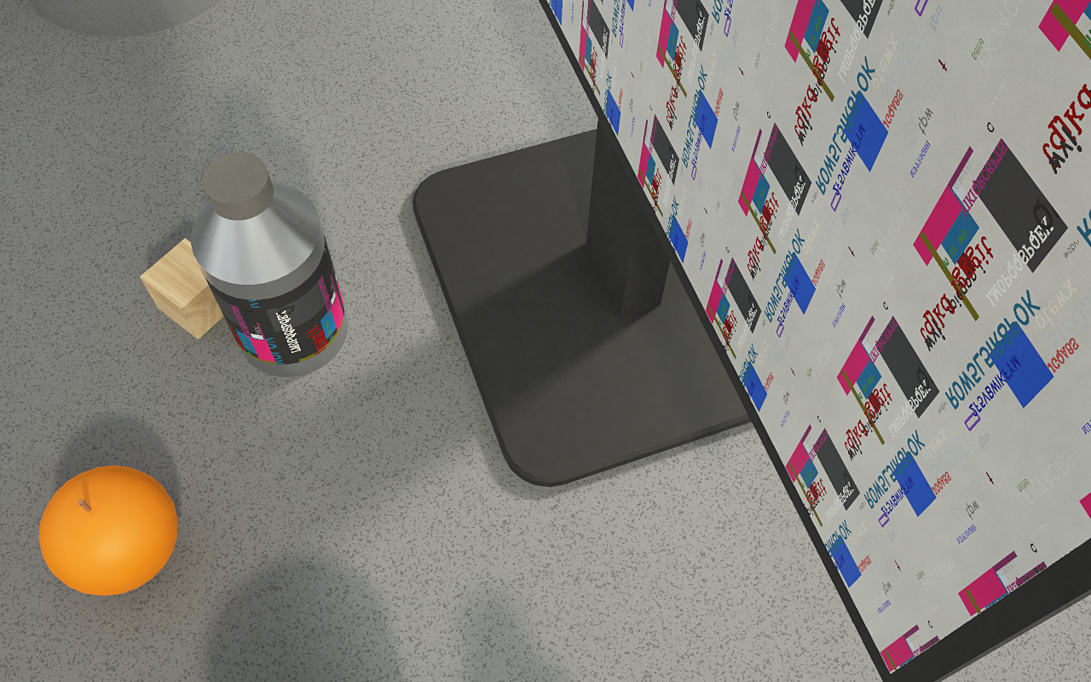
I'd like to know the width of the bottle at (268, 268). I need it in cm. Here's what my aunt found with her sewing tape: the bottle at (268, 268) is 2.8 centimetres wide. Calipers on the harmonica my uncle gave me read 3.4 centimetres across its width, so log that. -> 2.8 centimetres
